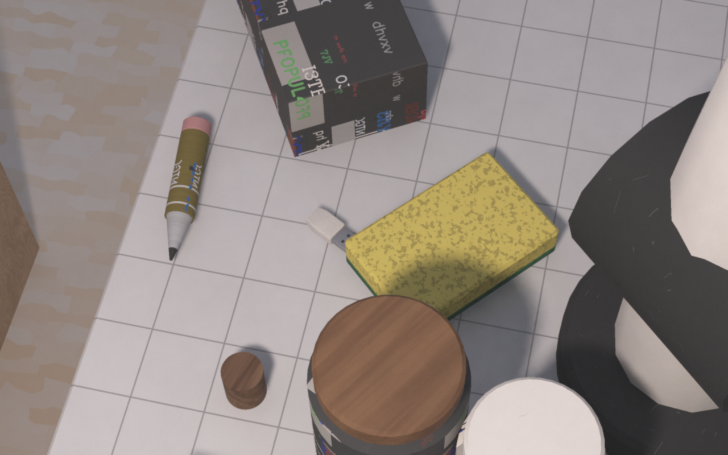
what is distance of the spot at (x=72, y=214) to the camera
about 165.4 cm
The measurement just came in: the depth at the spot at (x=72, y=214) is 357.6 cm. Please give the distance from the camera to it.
357.6 cm
